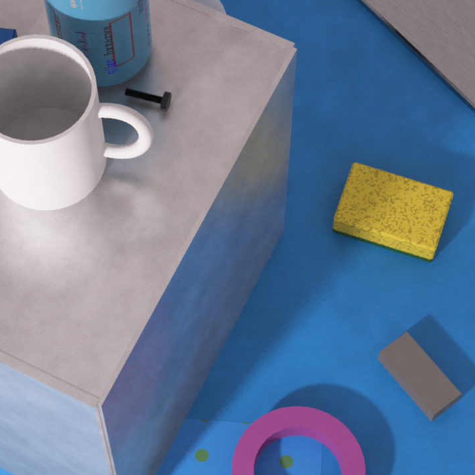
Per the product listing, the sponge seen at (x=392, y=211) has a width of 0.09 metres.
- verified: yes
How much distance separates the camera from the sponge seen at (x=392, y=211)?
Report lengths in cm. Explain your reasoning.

True size = 9.0 cm (your figure)
Edges: (341, 196), (442, 227)
Size in the image = √((442 − 341)² + (227 − 196)²) = 106 px
Focal length ≈ 1660 px
Depth = focal length × true size ÷ size in the image = 1660 × 9.0 ÷ 106 = 140.9 cm
